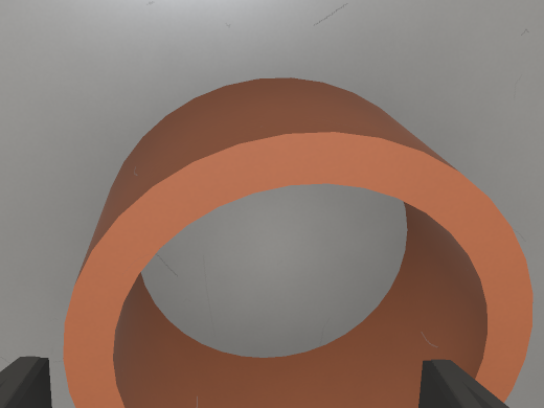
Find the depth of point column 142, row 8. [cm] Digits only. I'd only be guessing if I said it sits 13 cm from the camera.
12.9
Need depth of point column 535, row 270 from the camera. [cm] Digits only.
17.2
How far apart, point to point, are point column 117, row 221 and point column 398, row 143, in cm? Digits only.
5.1
